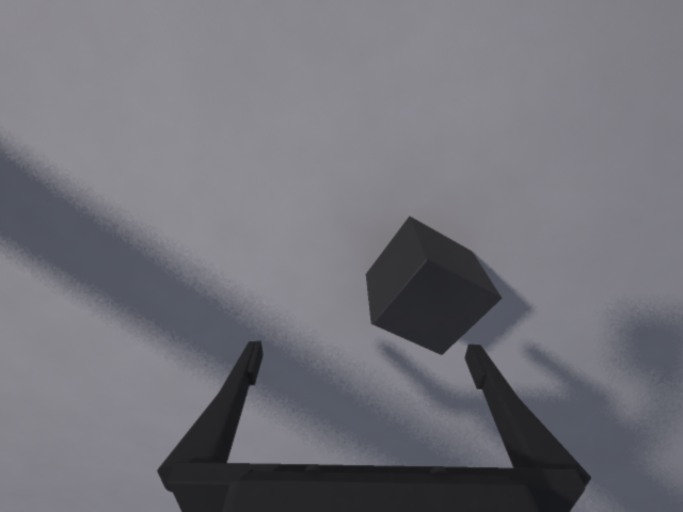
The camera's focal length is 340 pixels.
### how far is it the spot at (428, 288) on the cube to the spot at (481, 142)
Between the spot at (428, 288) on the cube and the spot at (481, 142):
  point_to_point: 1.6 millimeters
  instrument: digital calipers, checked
That 1.6 millimeters doesn't fit this picture. I'd estimate 79 millimeters.

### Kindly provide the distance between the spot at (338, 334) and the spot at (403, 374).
66 millimeters

